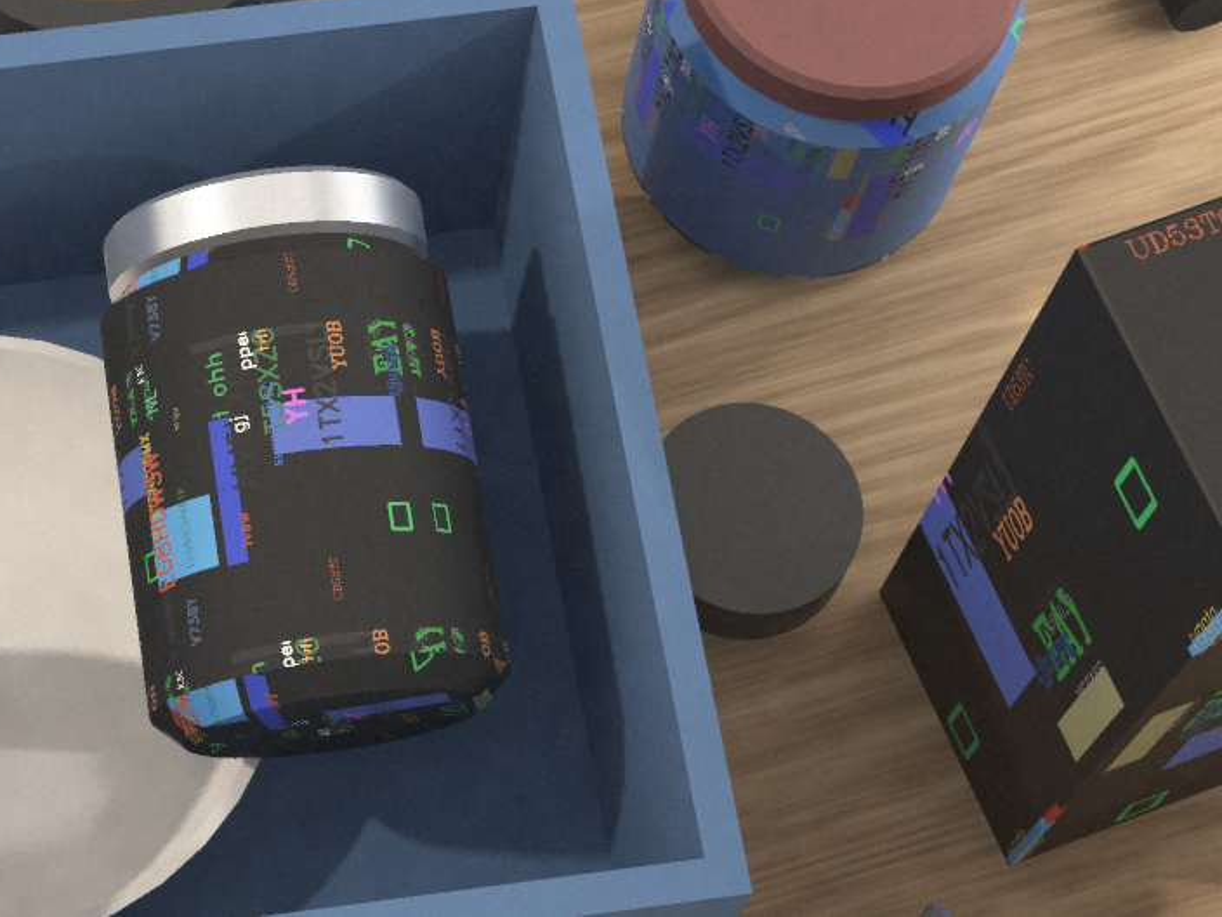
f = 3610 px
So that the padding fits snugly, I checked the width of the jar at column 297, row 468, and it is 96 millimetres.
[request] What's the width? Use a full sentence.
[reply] Width-wise, the jar at column 297, row 468 comes in at 96 millimetres.
